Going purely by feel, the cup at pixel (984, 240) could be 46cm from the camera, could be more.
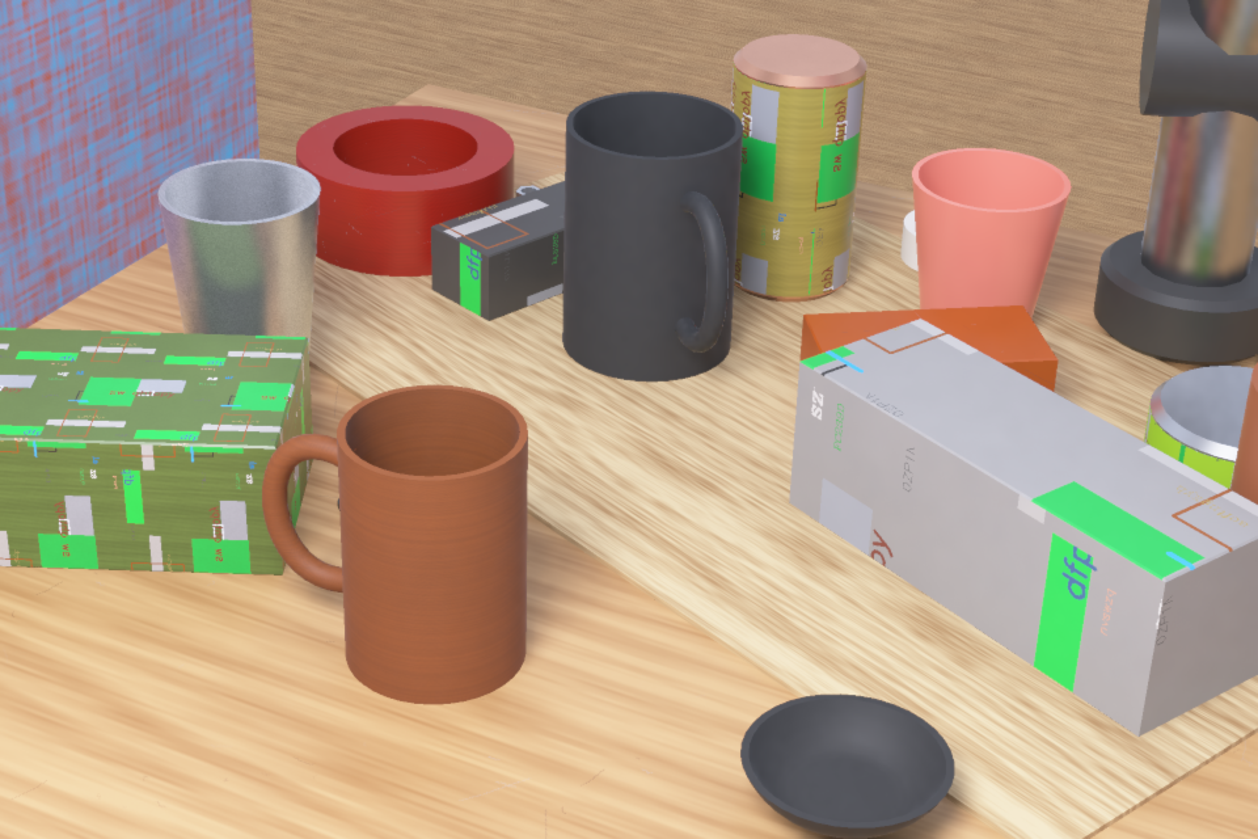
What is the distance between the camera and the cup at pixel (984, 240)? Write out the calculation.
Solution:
Actual size ≈ 6.8 cm
Endpoints: (914, 225), (1055, 236)
Apparent size = √((1055 − 914)² + (236 − 225)²) = 141 px
Focal length ≈ 2290 px
Depth = focal length × actual size ÷ apparent size = 2290 × 6.8 ÷ 141 = 110.4 cm
